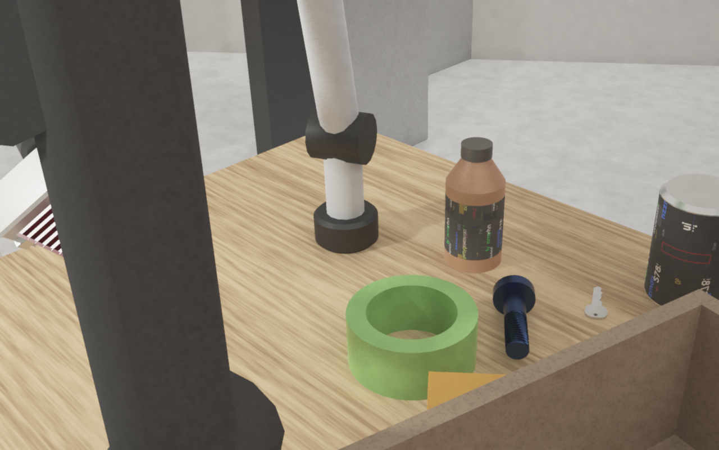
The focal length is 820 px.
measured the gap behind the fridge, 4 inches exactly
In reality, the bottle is 2 inches wide.
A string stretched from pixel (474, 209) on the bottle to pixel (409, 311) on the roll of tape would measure 5 inches.
